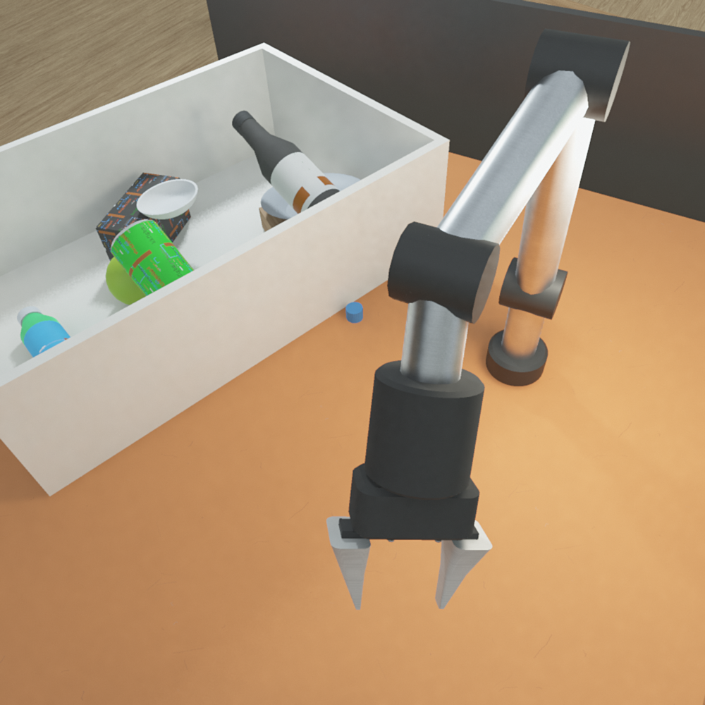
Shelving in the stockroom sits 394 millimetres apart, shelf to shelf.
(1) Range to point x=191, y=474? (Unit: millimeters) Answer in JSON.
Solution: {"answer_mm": 687}
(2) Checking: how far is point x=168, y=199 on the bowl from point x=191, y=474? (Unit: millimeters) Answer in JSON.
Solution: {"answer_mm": 413}
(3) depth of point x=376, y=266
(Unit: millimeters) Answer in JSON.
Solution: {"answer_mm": 837}
